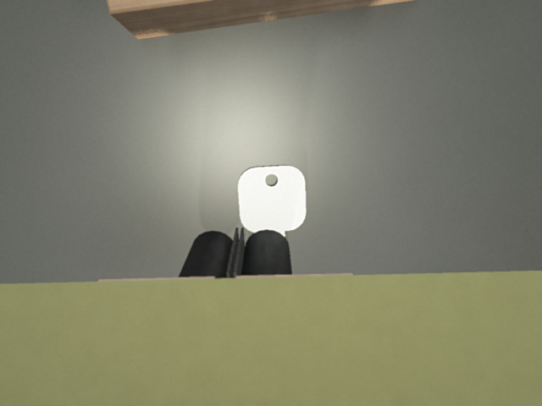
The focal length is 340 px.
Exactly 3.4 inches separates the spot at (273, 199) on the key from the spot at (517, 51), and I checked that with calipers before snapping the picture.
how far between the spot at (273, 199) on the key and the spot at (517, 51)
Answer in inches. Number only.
3.4
